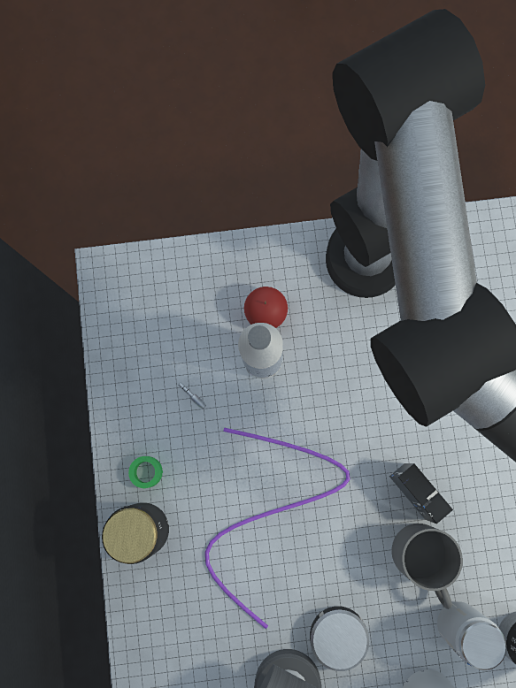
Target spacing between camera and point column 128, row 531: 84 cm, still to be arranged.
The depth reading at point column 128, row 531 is 92 cm.
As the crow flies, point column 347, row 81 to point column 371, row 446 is 57 cm.
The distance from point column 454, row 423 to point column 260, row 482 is 31 cm.
